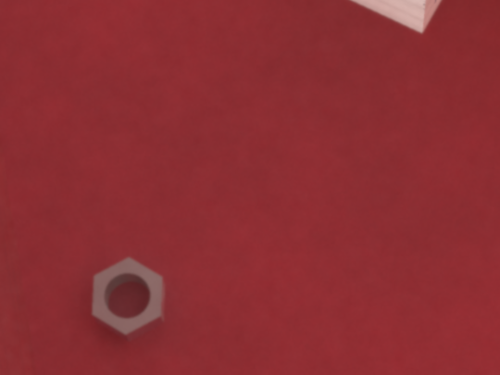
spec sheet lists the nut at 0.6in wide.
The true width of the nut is 0.6in.
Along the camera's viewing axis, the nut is 16.2in out.
